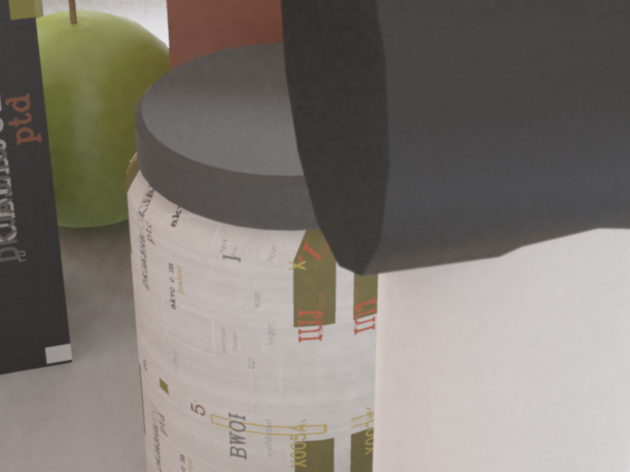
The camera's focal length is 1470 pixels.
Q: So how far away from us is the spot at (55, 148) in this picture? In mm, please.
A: 508
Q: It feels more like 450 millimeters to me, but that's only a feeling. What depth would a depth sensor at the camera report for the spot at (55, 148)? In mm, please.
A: 508
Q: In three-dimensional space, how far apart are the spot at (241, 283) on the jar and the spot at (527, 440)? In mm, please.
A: 128
